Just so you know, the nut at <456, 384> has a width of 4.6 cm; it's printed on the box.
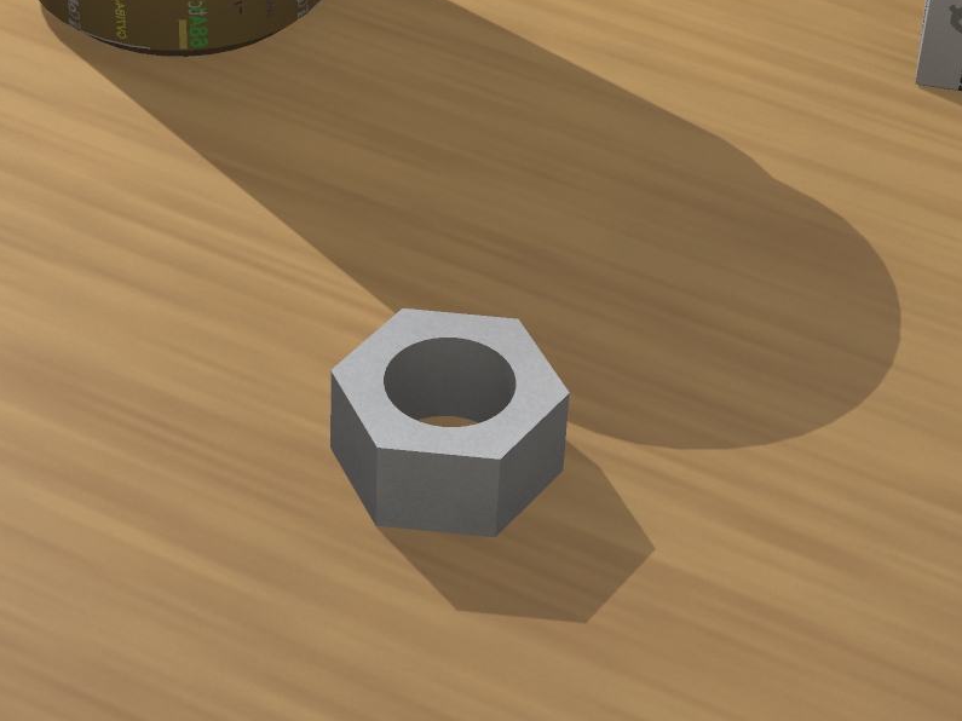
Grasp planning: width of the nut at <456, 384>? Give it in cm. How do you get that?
Real span = 4.6 cm (as stated)
There's nothing to calculate: the width is 4.6 cm.
